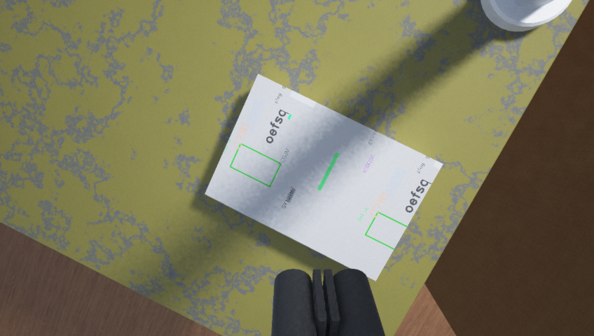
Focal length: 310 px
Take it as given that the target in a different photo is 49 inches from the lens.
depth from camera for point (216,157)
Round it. 16 inches.
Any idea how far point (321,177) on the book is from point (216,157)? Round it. 6 inches.
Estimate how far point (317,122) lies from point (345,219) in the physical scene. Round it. 5 inches.
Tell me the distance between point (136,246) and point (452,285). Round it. 34 inches.
